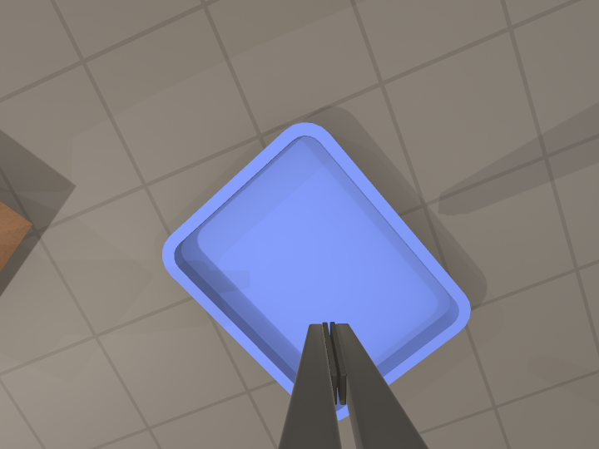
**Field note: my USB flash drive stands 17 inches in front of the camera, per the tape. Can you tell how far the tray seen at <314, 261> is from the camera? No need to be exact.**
6 inches

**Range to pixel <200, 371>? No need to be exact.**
7 inches

